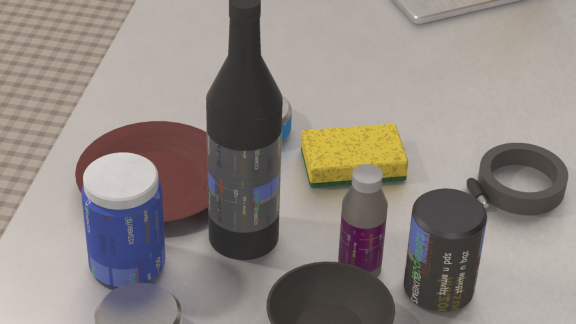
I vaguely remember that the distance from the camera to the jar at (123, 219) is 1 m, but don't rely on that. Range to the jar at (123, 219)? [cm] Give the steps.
Real size ≈ 7.9 cm
Edges: (84, 223), (162, 215)
Apparent size = √((162 - 84)² + (223 - 215)²) = 78 px
Focal length ≈ 1260 px
Depth = focal length × real size / apparent size = 1260 × 7.9 / 78 = 127.6 cm
